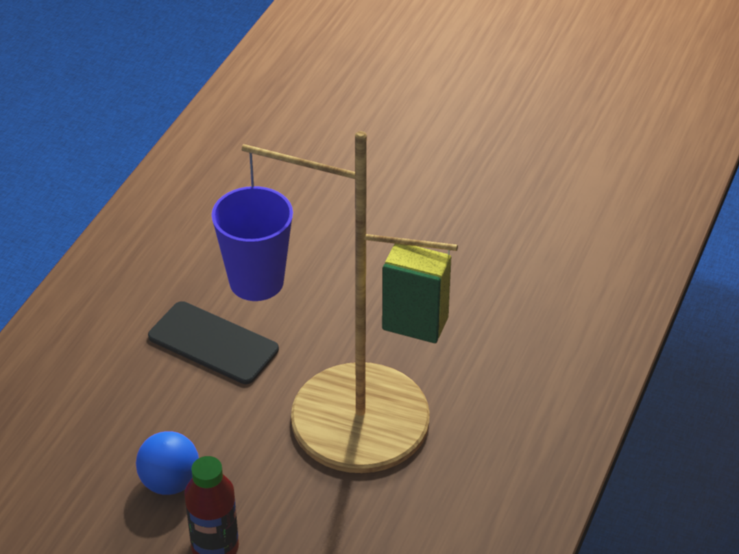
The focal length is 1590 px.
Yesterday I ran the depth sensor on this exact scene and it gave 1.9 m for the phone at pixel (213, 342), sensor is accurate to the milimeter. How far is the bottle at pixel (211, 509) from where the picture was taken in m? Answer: 1.62 m.
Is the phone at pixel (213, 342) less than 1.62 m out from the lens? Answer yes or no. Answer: No.
